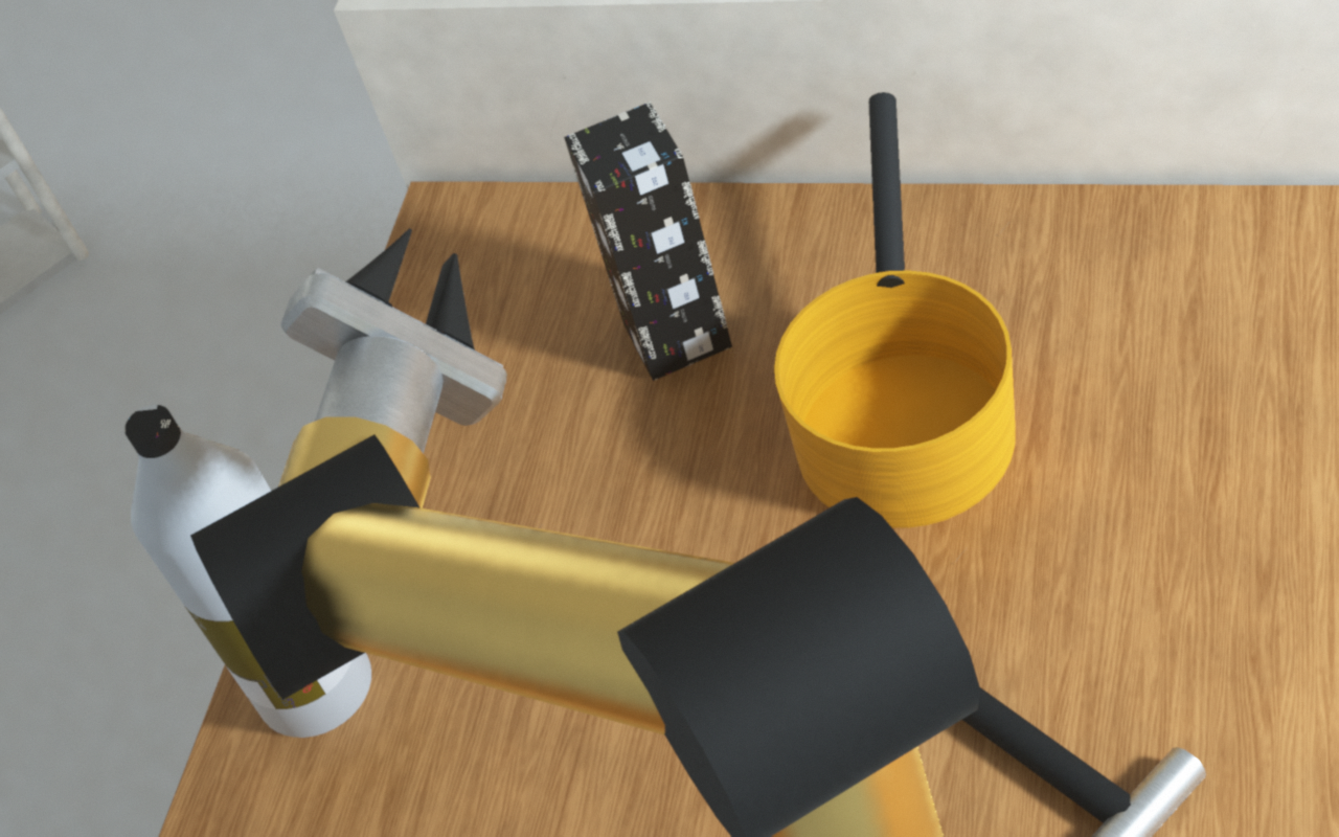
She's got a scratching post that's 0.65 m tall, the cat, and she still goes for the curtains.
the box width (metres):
0.08
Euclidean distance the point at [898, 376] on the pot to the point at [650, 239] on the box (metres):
0.22
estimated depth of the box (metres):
1.46
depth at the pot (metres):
1.52
